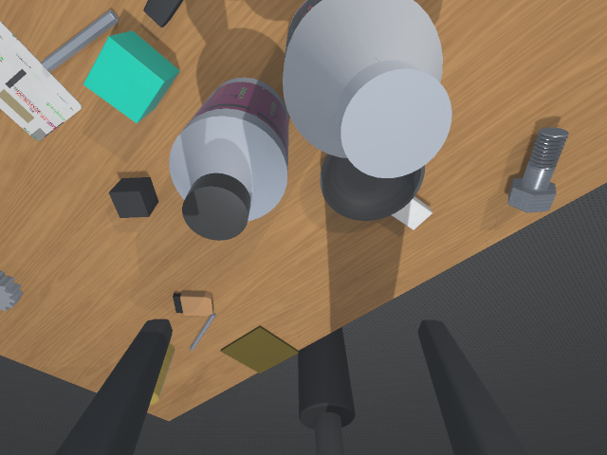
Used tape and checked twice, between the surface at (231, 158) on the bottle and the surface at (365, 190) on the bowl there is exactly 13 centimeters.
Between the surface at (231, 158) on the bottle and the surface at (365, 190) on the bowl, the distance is 13 centimeters.
